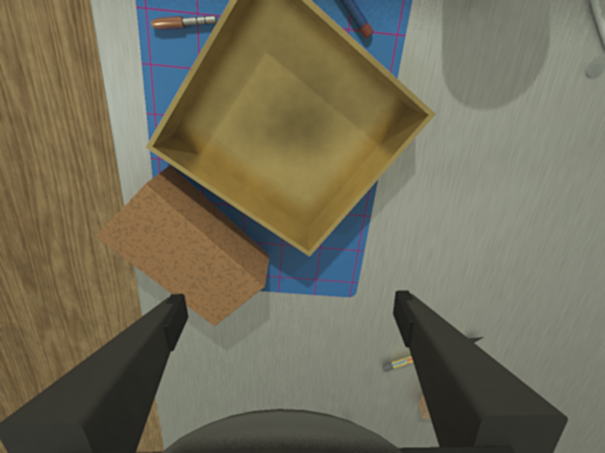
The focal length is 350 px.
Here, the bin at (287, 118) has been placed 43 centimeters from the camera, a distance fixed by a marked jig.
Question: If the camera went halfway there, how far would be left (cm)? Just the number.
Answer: 21.5

